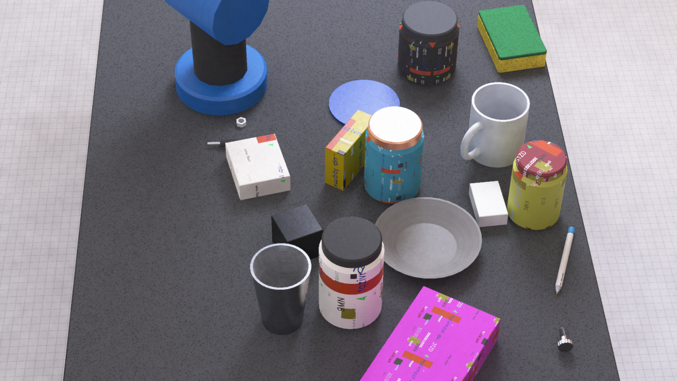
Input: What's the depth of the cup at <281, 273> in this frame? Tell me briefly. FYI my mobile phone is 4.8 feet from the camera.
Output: Roughly 5.6 feet from the viewpoint.
